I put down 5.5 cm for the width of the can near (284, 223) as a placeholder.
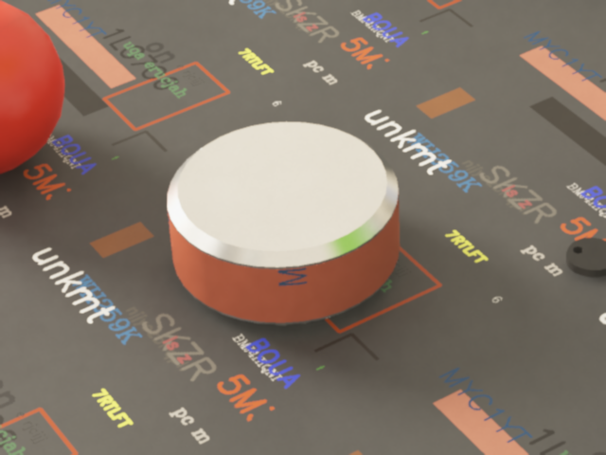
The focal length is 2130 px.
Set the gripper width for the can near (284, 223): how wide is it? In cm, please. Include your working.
Distance from the camera ≈ 77.7 cm
Edges: (169, 228), (399, 218)
Span in pixels = √((399 - 169)² + (228 - 218)²) = 230 px
True span = distance from the camera · span in pixels / focal length = 77.7 · 230 / 2130 = 8.4 cm
